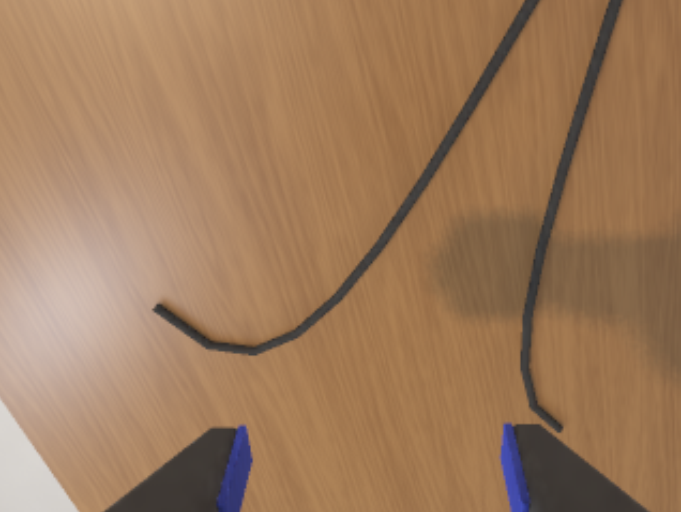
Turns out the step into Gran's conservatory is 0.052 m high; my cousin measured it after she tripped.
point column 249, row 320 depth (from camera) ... 0.227 m
